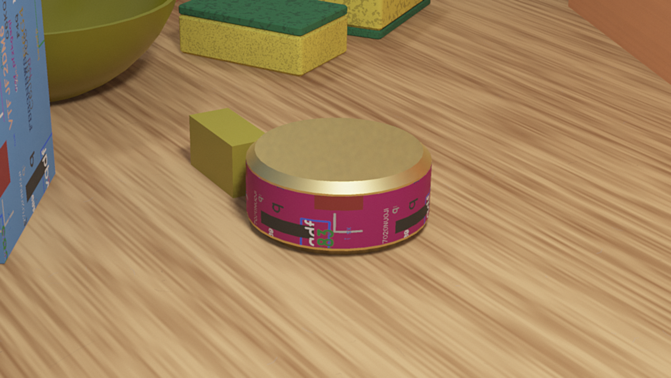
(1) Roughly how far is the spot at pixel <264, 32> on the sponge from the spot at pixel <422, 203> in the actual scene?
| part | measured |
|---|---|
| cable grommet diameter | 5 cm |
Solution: approximately 24.5 cm
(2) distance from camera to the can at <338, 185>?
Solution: approximately 52.6 cm
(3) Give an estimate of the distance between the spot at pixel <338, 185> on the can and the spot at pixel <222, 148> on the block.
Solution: approximately 8.8 cm
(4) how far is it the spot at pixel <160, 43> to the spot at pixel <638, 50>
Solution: approximately 31.3 cm
